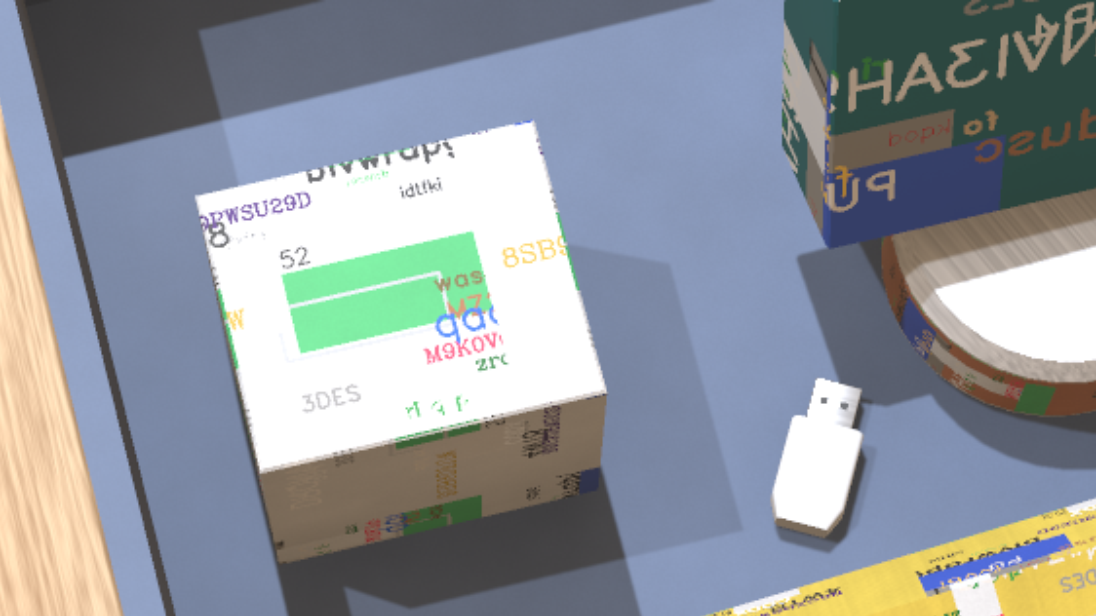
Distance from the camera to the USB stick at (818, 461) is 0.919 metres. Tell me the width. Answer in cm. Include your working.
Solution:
Distance from the camera = 91.9 cm (your figure)
Endpoints: (784, 447), (855, 466)
Size in pixels = sqrt((855 - 784)^2 + (466 - 447)^2) = 73 px
Focal length: about 3640 px
Physical size = distance from the camera * size in pixels / focal length = 91.9 * 73 / 3640 = 1.8 cm
